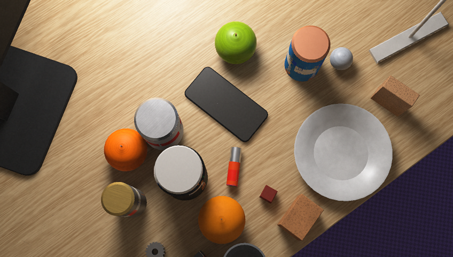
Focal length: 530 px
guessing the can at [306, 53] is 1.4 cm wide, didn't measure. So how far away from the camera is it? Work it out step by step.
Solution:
True size ≈ 6.3 cm
Opposite edges: (289, 47), (324, 59)
Apparent size = √((324 − 289)² + (59 − 47)²) = 37 px
Distance from the camera = focal length × true size / apparent size = 530 × 6.3 / 37 = 90.2 cm
